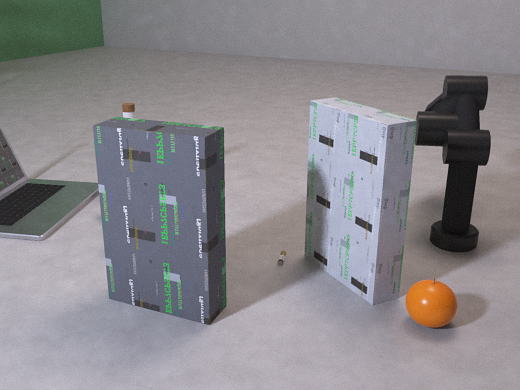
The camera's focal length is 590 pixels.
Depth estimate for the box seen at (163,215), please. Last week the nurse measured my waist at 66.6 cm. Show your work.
True size ≈ 20.4 cm
Endpoints: (102, 221), (225, 220)
Size in the image = √((225 - 102)² + (221 - 220)²) = 123 px
Distance = focal length × true size / size in the image = 590 × 20.4 / 123 = 97.9 cm
